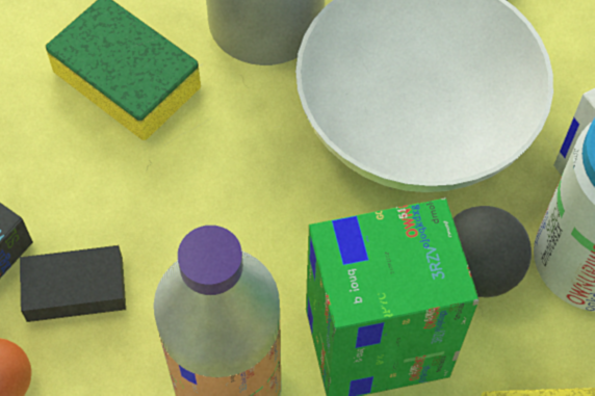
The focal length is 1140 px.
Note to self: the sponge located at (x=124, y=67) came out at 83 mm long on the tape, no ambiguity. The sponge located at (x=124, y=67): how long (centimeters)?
8.3 cm
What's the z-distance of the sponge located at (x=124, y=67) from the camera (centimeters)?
66.6 cm
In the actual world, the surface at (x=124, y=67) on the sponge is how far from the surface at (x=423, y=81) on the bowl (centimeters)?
17.8 cm
